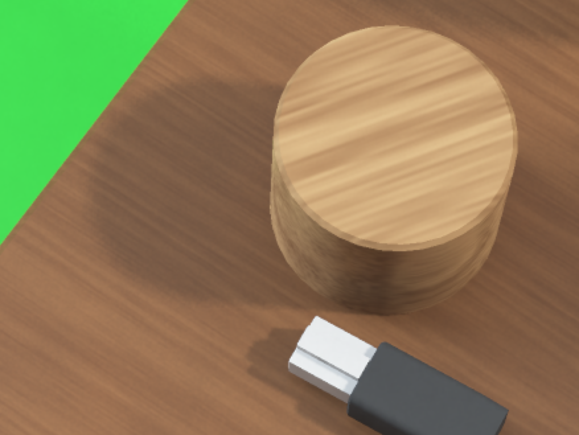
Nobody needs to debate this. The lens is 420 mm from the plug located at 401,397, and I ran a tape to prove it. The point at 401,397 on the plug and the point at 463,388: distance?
10 mm.
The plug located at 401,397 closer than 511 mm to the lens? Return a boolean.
True
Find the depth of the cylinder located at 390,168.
411 mm.
